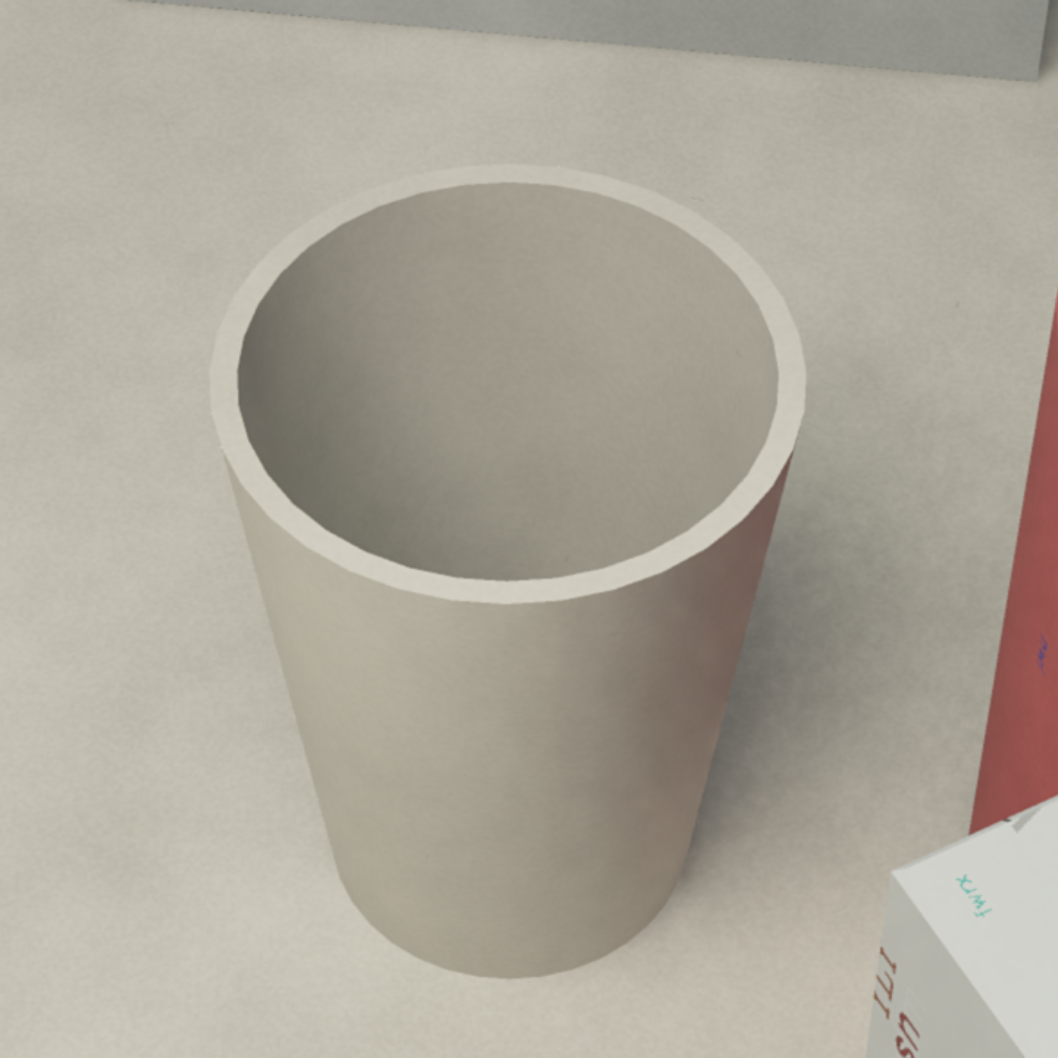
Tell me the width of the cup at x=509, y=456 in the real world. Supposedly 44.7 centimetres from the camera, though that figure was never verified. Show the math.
Depth ≈ 39.6 cm
Endpoints: (272, 633), (782, 493)
Size in the image = √((782 - 272)² + (633 - 493)²) = 529 px
Focal length ≈ 3590 px
True size = depth · size in the image / focal length = 39.6 · 529 / 3590 = 5.8 cm
